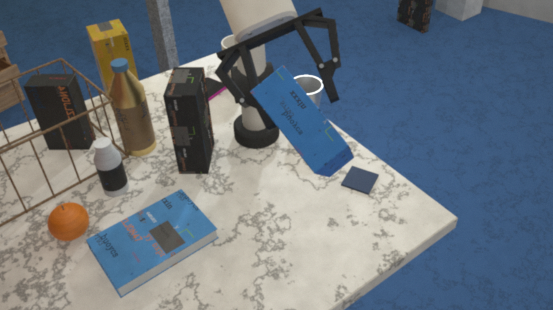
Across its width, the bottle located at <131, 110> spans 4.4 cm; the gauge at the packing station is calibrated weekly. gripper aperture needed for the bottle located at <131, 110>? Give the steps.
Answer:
Physical size: about 4.4 cm (given)
So the width is 4.4 cm.
